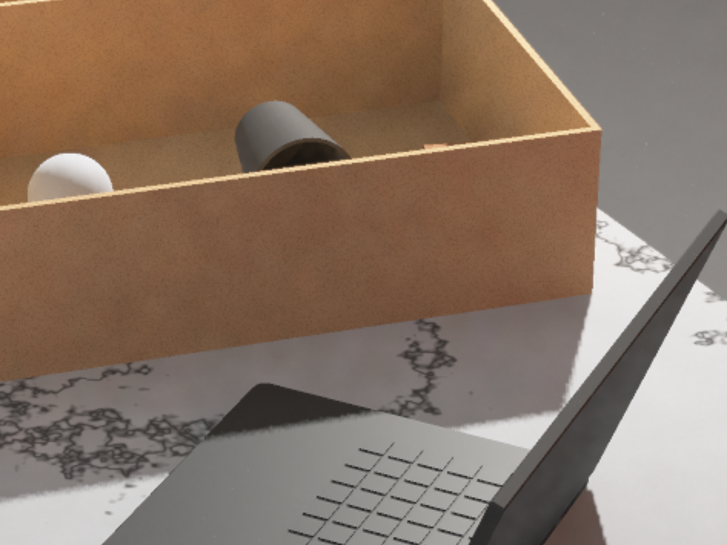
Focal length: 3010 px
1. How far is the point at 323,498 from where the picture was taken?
174 centimeters
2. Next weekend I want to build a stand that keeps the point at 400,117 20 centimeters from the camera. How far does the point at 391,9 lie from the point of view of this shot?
217 centimeters
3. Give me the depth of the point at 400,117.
219 centimeters
